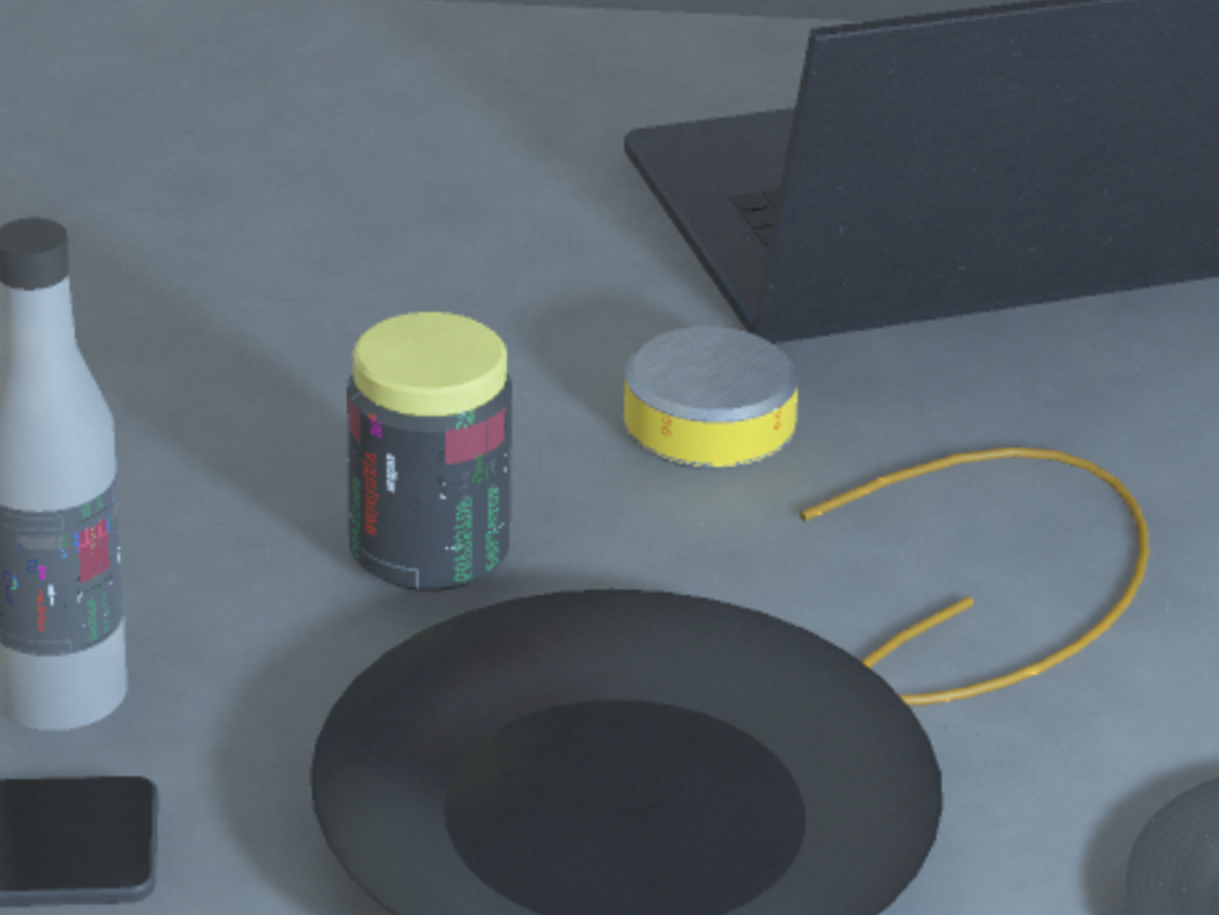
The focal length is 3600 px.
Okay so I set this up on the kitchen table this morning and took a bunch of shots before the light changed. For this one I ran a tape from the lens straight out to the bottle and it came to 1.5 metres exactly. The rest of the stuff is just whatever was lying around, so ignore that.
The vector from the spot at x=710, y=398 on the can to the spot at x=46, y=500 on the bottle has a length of 0.37 metres.
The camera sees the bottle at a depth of 1.5 metres.
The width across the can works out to 0.08 metres.
